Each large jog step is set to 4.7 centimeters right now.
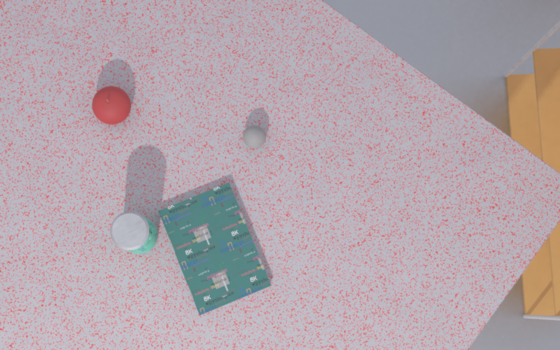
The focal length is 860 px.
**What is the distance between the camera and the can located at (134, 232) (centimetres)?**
roughly 145 centimeters

